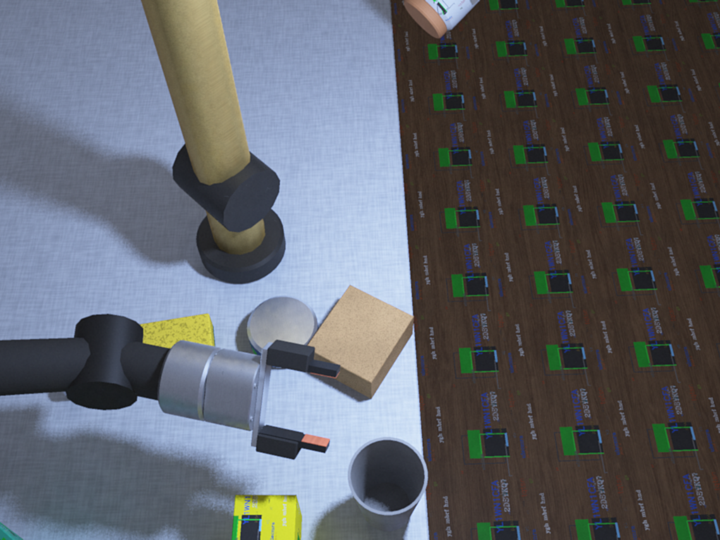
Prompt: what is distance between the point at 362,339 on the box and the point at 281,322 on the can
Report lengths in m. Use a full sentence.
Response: The direct distance between the point at 362,339 on the box and the point at 281,322 on the can works out to 0.102m.

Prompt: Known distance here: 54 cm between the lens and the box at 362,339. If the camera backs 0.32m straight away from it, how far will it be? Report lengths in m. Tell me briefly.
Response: That comes to 0.86m.

